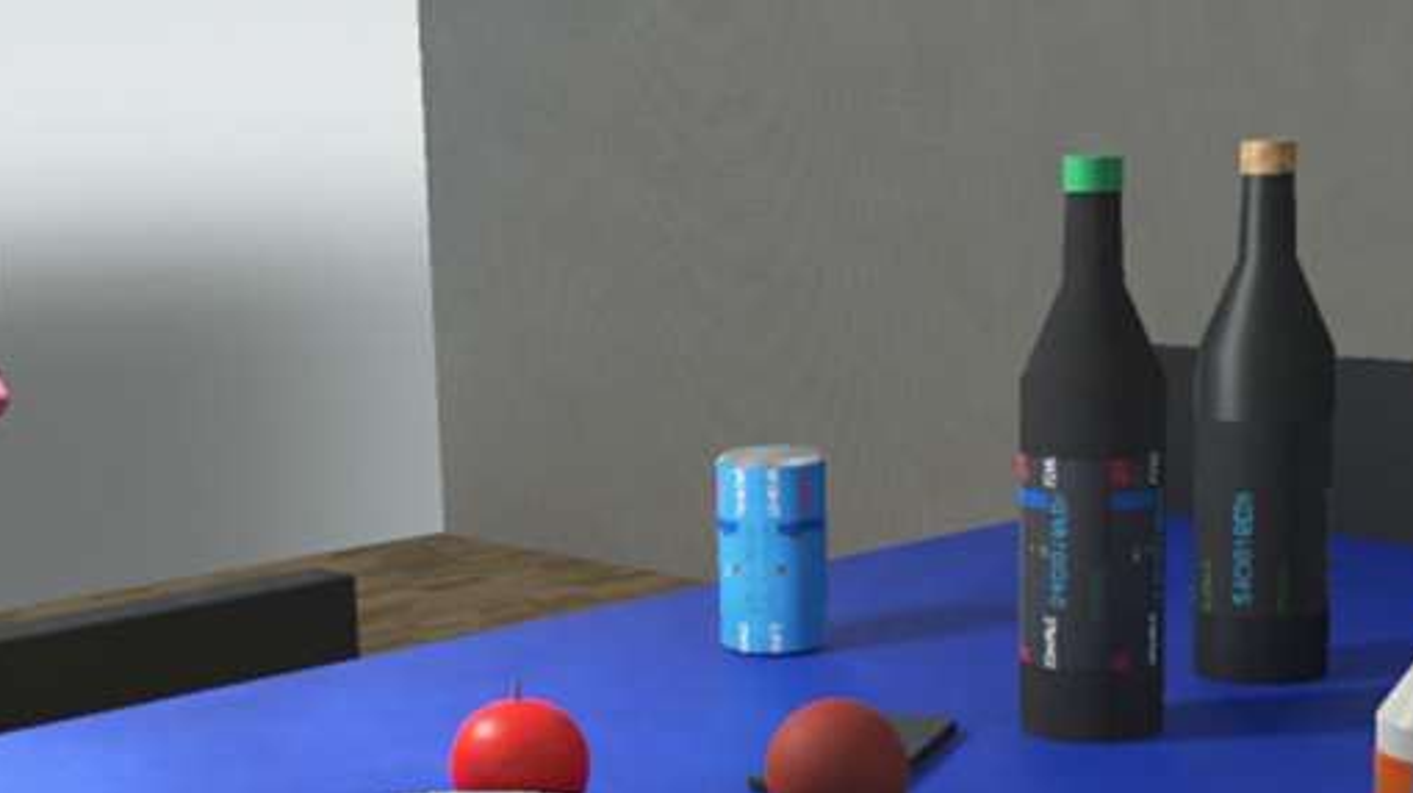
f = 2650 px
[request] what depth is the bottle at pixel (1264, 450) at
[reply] I'd say 146.5 cm.
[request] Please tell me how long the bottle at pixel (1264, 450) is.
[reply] Roughly 30.2 cm.
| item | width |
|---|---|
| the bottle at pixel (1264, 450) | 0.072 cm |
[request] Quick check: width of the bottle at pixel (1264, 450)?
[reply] I think there's been a mix-up: it looks like 7.3 cm, not 0.072 cm.
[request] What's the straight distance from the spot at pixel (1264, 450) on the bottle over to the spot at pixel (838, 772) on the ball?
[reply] 41.1 cm
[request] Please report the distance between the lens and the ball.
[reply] About 119.7 cm.
